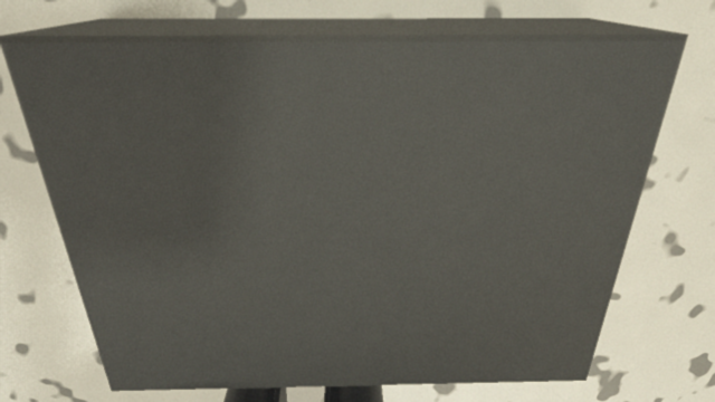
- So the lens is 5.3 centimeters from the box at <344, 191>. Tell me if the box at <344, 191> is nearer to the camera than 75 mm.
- yes
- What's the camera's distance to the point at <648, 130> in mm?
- 51 mm
